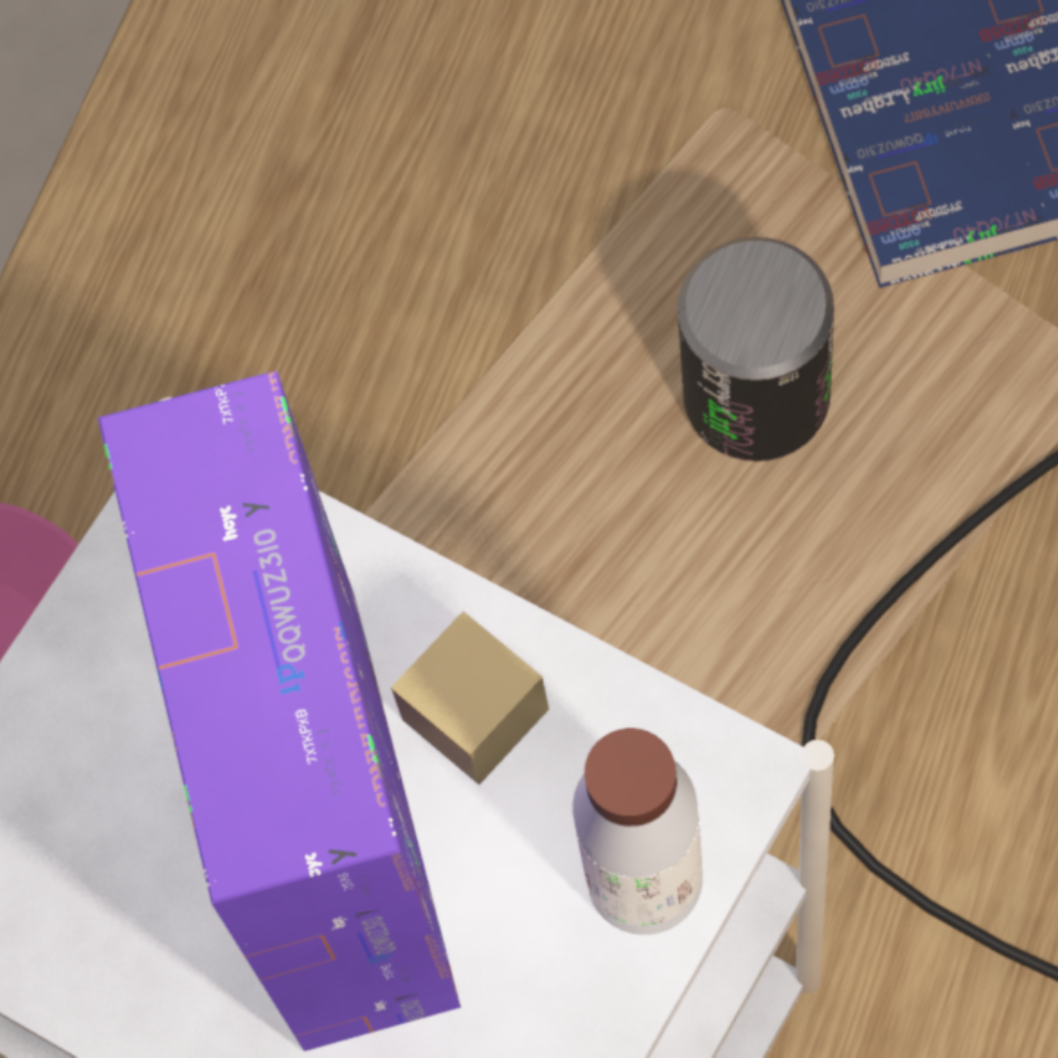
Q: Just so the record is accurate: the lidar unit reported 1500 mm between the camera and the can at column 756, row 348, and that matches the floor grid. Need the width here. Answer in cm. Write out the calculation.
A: Distance = 150.0 cm (given)
Edges: (681, 348), (832, 348)
Apparent span = 832 - 681 = 151 px
Focal length: about 3280 px
Real span = distance * apparent span / focal length = 150.0 * 151 / 3280 = 6.9 cm
